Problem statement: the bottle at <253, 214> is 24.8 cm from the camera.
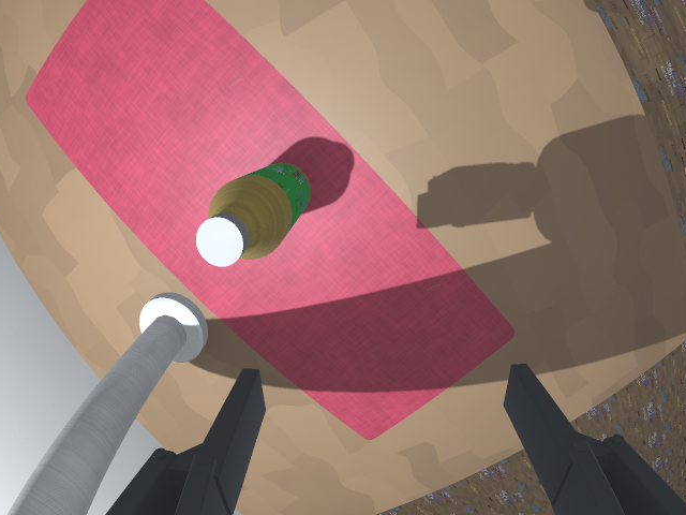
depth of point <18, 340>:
48.4 cm
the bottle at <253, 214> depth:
24.8 cm
